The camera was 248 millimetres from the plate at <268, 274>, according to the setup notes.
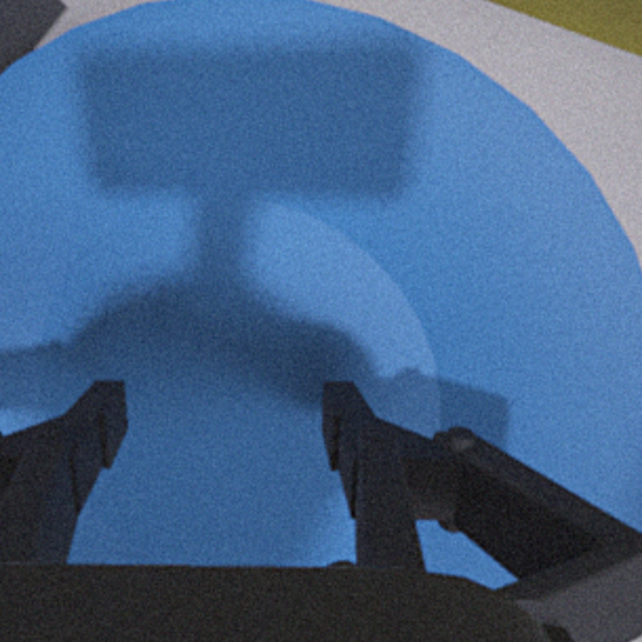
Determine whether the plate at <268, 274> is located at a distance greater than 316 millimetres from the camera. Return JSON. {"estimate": false}
